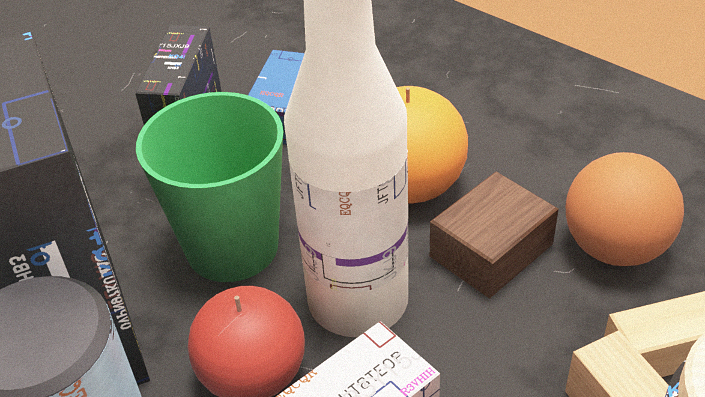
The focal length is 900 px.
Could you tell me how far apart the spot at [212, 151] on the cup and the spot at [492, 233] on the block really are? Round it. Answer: ~18 cm
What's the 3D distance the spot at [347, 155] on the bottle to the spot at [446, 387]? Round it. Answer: ~15 cm
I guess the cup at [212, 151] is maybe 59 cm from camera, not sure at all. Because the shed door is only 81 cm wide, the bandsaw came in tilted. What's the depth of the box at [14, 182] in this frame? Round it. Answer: ~38 cm
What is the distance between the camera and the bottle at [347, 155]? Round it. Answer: ~42 cm
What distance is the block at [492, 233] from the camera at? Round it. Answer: ~52 cm
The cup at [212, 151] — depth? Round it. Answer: ~56 cm
